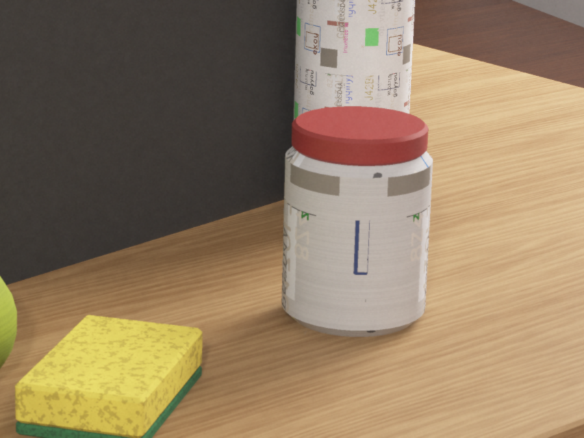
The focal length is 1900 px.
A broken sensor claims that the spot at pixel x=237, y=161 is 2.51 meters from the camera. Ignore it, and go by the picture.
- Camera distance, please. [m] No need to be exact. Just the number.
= 1.25
